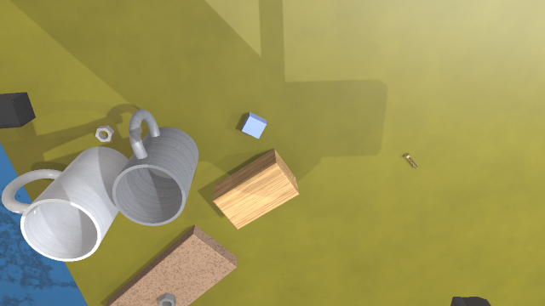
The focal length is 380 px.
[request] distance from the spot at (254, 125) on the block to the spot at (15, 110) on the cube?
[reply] 240 mm
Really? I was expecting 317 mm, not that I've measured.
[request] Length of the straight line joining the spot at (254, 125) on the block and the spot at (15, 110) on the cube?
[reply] 240 mm
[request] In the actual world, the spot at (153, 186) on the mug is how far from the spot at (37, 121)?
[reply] 144 mm
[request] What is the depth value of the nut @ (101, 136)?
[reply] 417 mm
